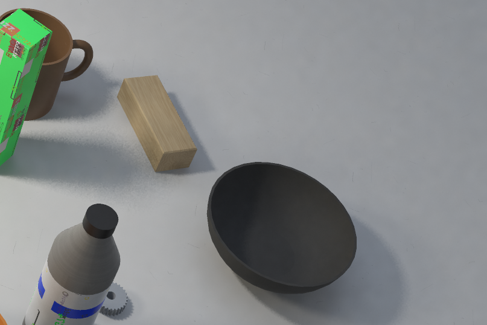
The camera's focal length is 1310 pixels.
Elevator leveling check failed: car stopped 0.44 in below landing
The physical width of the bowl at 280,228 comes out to 6.5 in.
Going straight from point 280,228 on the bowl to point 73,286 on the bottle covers 14.2 in.
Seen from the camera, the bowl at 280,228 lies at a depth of 58 in.
